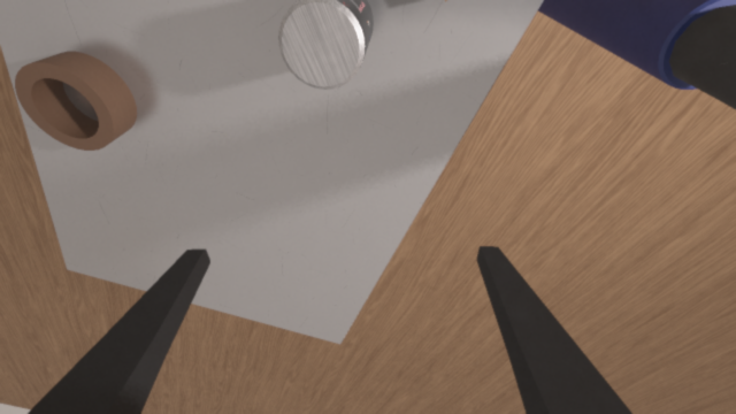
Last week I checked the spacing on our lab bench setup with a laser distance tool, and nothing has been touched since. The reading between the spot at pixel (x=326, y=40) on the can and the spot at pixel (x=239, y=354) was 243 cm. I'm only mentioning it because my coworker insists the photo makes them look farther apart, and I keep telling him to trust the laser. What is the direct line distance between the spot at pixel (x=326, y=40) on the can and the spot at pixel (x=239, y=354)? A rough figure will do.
243 cm.
